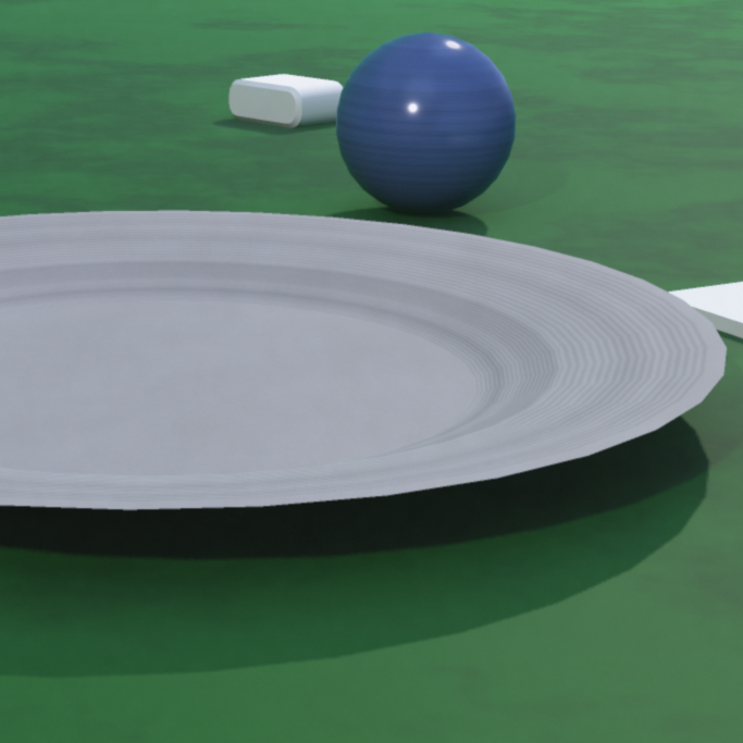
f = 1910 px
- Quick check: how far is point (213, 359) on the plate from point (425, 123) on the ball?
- Estimated: 0.159 m.
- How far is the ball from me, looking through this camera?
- The depth is 0.517 m.
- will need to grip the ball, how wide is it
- It's about 0.05 m across.
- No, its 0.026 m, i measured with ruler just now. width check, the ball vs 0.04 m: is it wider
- nope
